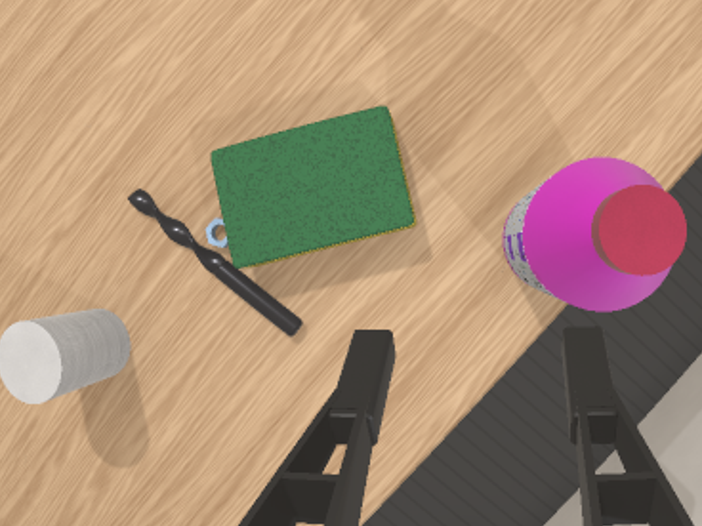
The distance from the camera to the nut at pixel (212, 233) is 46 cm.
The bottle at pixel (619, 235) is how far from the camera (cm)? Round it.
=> 23 cm
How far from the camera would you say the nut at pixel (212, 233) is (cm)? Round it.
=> 46 cm
